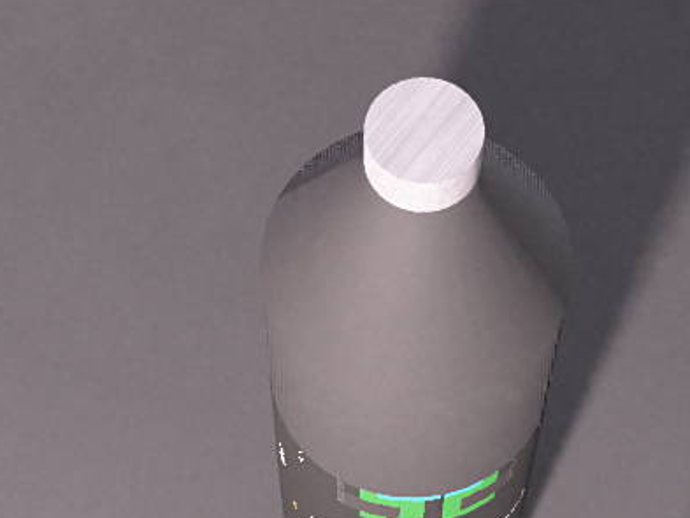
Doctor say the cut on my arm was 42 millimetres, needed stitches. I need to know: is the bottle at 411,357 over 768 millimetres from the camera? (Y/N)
N
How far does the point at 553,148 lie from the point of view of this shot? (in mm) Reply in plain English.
I'd estimate 909 millimetres.
